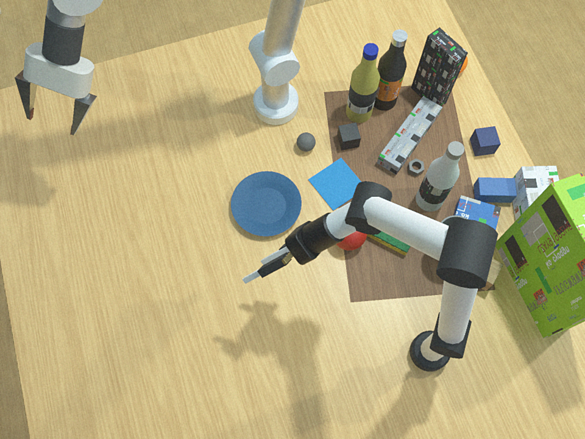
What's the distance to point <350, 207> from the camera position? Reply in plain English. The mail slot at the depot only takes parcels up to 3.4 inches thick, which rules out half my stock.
I'd say 36.6 inches.
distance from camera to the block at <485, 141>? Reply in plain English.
Looks like 52.4 inches.
